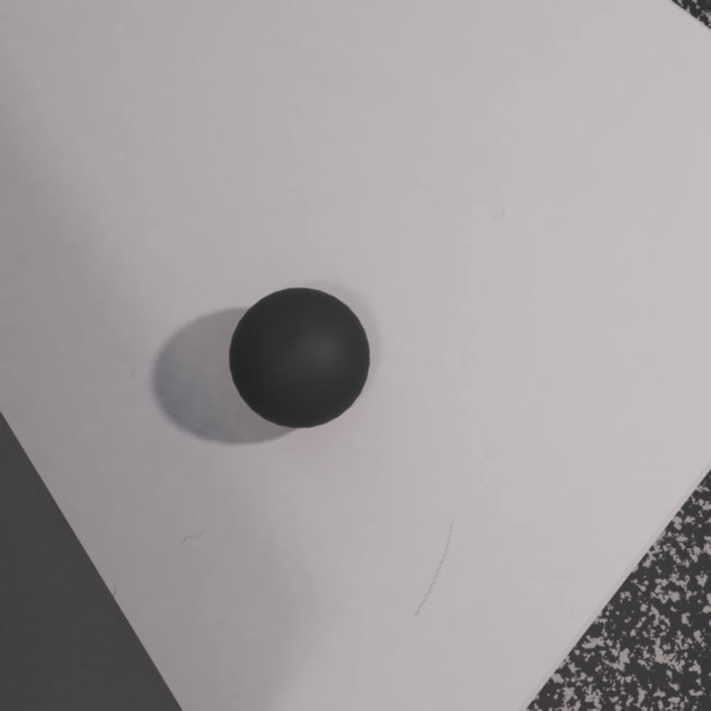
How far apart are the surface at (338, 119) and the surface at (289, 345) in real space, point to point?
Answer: ~90 mm
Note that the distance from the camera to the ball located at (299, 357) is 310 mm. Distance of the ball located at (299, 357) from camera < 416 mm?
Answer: Yes
